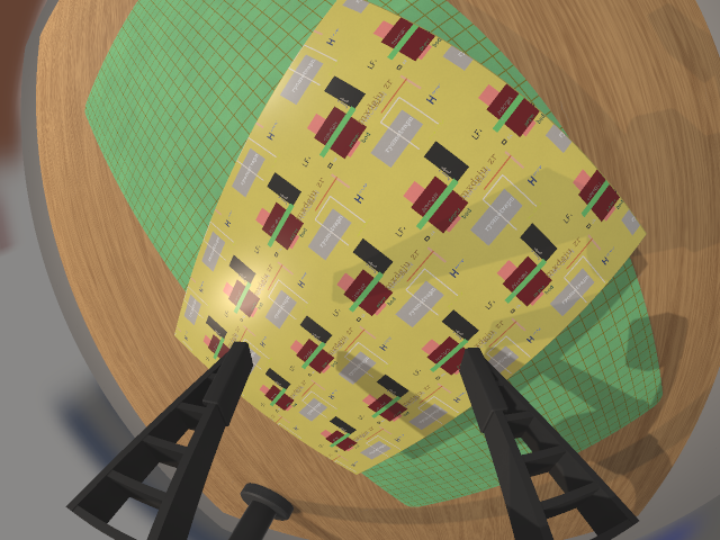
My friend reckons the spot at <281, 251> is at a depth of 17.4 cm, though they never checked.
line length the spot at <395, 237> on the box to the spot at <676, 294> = 23 cm
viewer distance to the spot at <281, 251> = 14.7 cm
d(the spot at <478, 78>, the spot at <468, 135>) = 2.6 cm
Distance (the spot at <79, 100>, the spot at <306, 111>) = 39.8 cm
